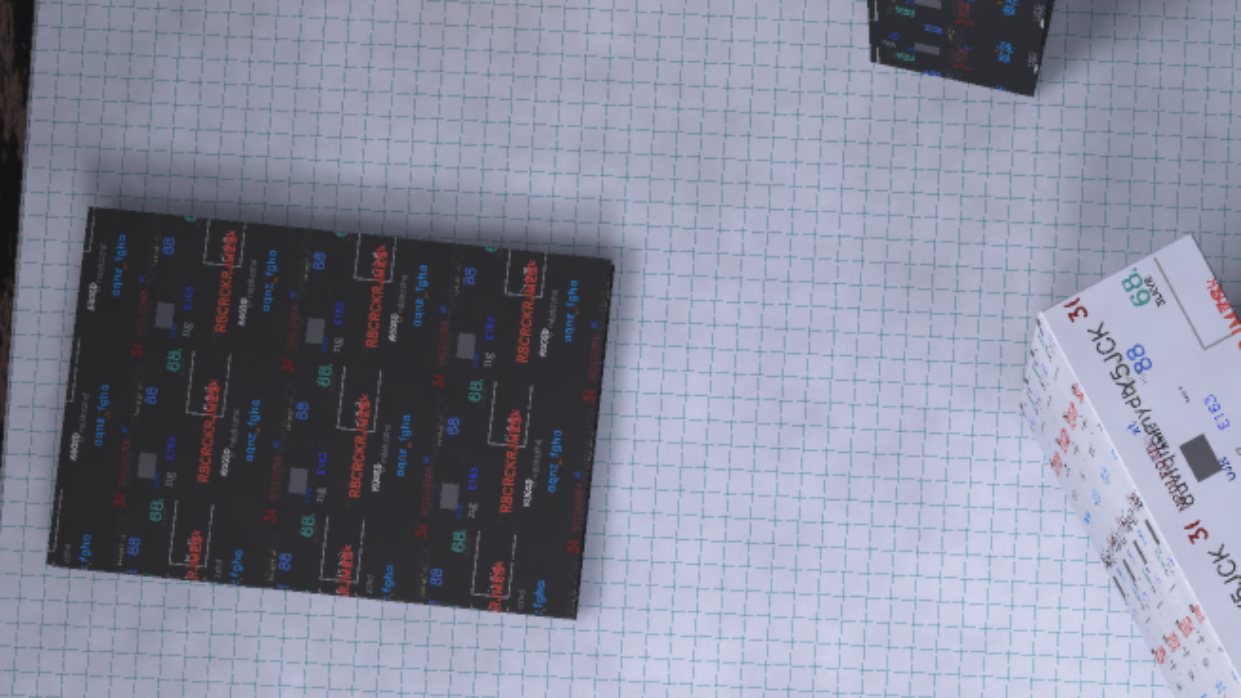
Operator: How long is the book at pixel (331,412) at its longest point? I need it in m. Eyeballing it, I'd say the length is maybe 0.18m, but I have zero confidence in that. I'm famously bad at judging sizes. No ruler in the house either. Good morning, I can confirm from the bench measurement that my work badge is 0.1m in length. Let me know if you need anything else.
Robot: 0.21
